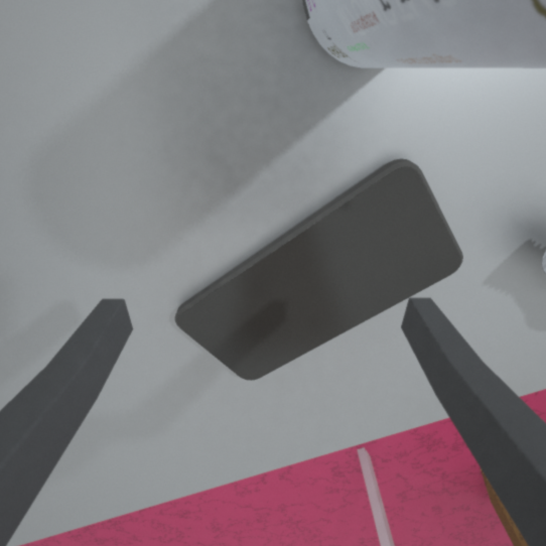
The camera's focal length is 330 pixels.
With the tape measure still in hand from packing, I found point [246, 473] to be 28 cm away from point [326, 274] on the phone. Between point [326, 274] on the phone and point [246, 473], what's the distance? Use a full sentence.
A string stretched from point [326, 274] on the phone to point [246, 473] would measure 28 cm.
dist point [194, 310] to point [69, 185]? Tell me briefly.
From point [194, 310] to point [69, 185] it is 10.8 cm.
